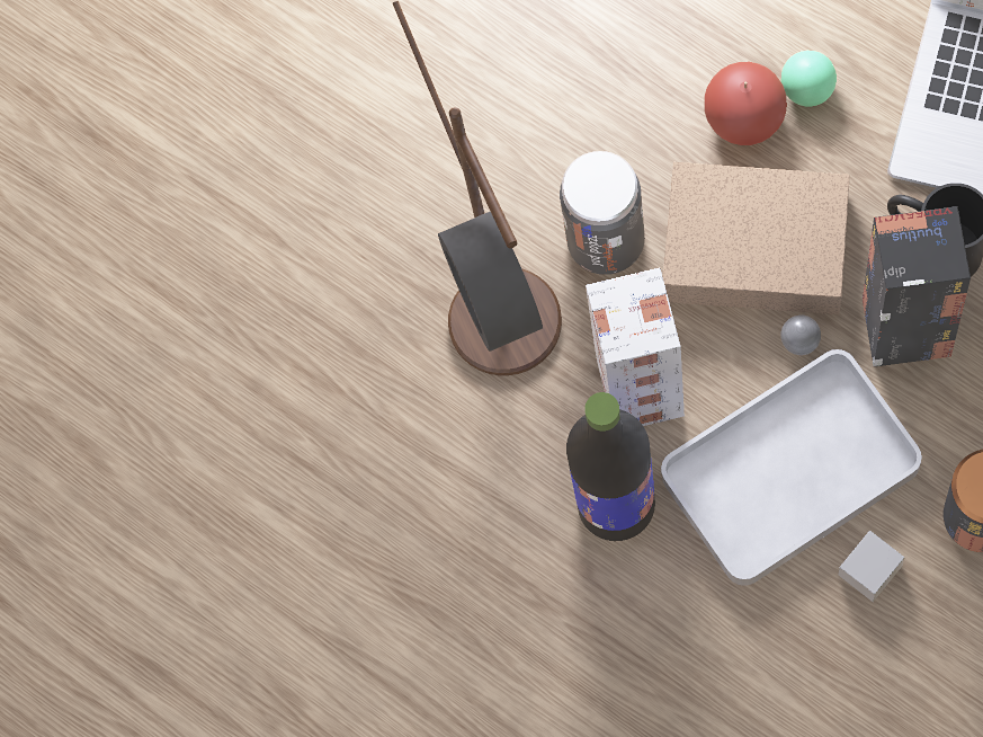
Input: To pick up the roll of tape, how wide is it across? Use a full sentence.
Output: The true width of the roll of tape is 0.05 metres.
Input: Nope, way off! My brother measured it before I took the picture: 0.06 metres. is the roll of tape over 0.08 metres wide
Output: no
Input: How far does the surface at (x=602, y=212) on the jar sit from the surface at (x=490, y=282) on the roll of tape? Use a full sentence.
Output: A string stretched from the surface at (x=490, y=282) on the roll of tape to the surface at (x=602, y=212) on the jar would measure 0.43 metres.
